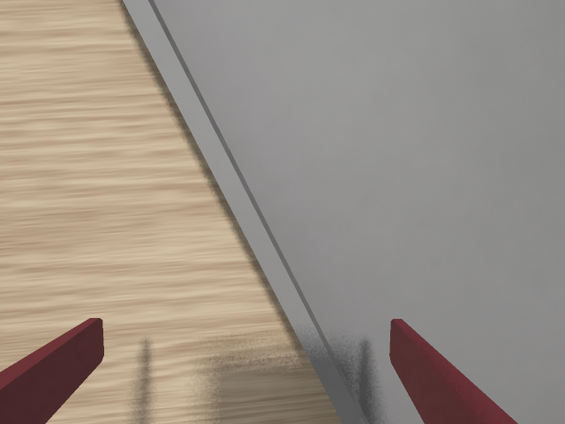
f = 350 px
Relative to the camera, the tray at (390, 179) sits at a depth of 13.8 cm.
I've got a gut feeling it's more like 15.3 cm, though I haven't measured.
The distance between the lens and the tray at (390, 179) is 13.8 cm.
